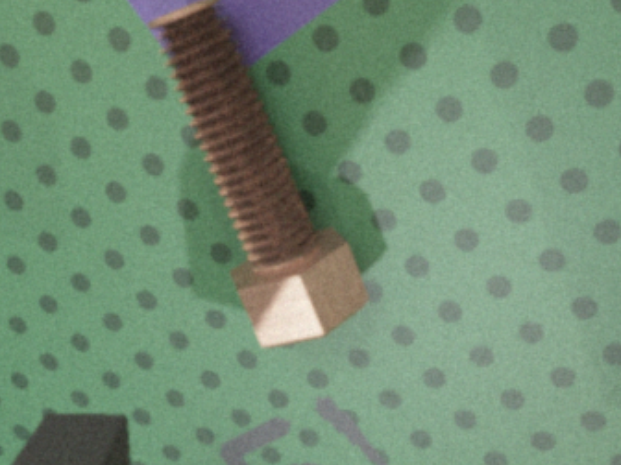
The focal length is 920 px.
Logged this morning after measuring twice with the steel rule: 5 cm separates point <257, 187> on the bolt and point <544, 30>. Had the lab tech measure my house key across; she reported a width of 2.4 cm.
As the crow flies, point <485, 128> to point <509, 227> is 2 cm.
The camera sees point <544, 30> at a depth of 14 cm.
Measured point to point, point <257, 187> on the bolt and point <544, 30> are 5 cm apart.
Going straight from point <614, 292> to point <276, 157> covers 6 cm.
